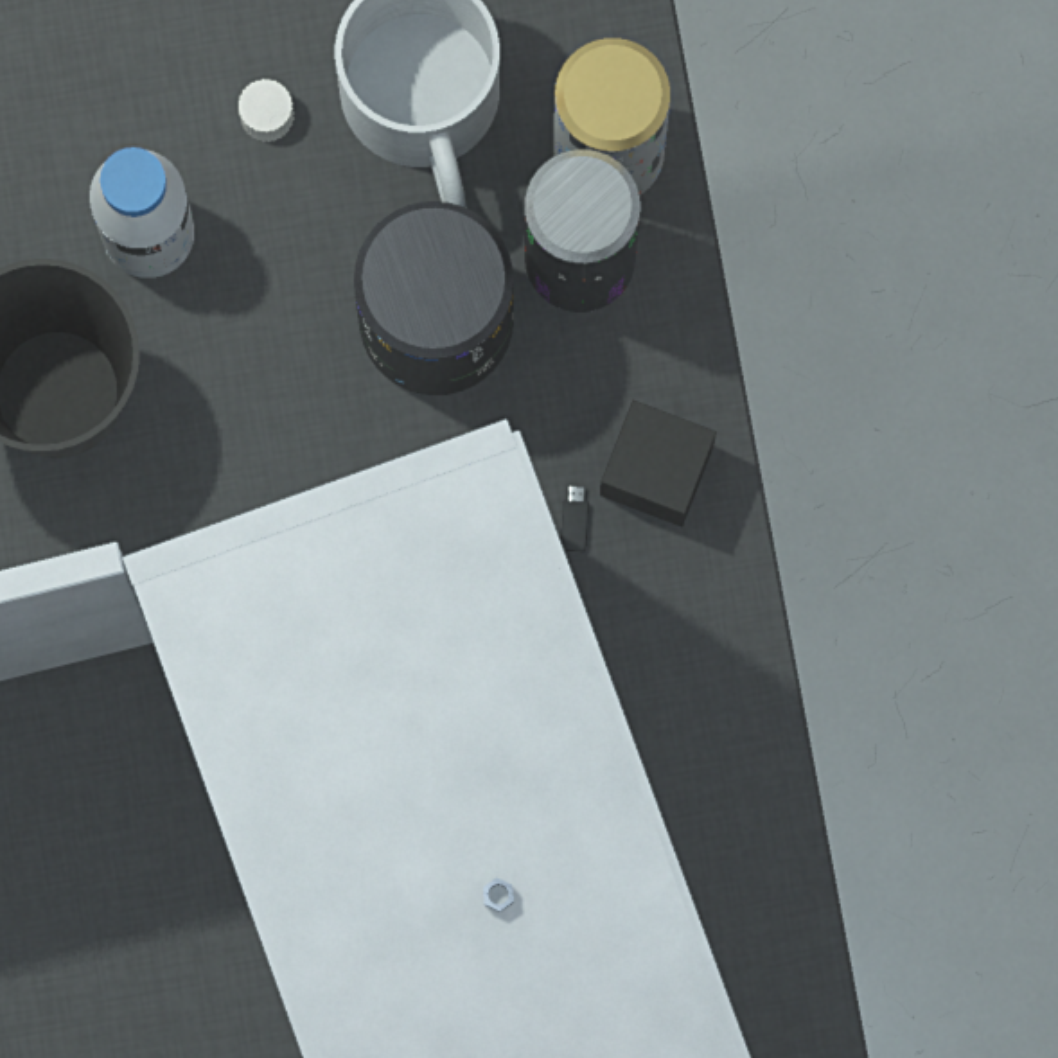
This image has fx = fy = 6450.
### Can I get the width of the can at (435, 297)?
~0.07 metres.

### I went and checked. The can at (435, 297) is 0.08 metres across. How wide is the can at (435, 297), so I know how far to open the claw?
0.08 metres.

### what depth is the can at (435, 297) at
~3.3 metres.

